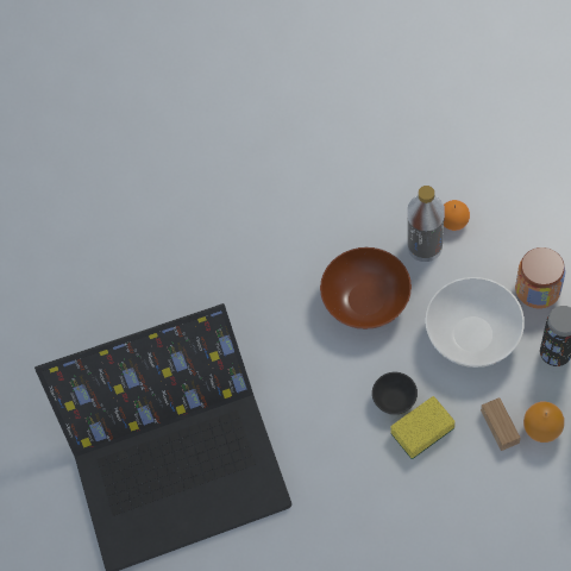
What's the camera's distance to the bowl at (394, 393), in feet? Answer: 7.4 feet.
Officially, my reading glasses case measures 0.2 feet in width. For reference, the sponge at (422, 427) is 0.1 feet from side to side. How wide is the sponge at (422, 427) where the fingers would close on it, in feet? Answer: 0.1 feet.
